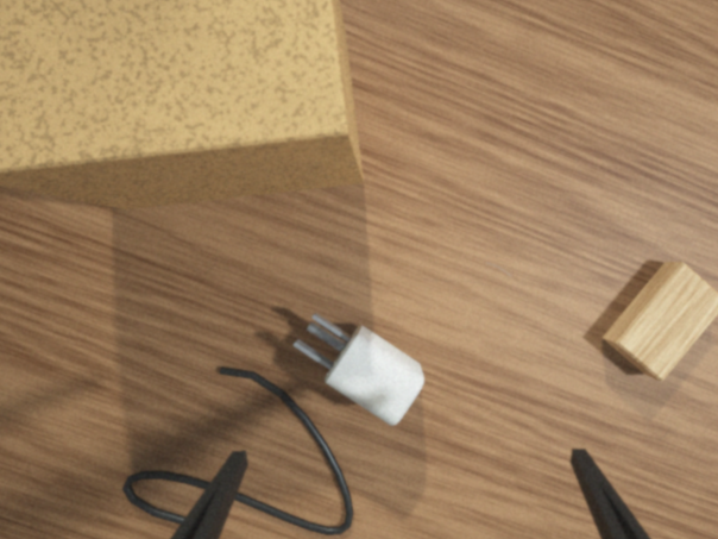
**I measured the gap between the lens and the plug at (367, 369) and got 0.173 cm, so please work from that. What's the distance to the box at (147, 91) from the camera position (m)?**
About 0.129m

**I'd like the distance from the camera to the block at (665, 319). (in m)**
About 0.184m

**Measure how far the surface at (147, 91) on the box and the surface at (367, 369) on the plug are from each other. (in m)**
About 0.11m

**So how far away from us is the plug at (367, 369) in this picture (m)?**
About 0.173m, going by the photo. Is 0.173 cm a typo?

